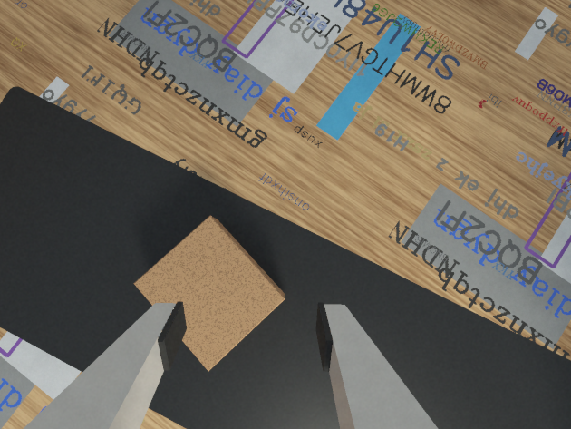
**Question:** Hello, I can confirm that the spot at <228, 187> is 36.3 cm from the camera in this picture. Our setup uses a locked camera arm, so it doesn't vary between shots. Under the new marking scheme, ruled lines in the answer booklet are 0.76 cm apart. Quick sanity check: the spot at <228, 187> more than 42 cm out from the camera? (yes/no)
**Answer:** no

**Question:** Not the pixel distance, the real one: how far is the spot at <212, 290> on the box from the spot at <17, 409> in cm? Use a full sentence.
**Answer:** As the crow flies, the spot at <212, 290> on the box to the spot at <17, 409> is 28.5 cm.

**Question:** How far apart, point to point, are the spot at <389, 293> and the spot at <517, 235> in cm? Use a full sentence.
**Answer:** A string stretched from the spot at <389, 293> to the spot at <517, 235> would measure 18.5 cm.

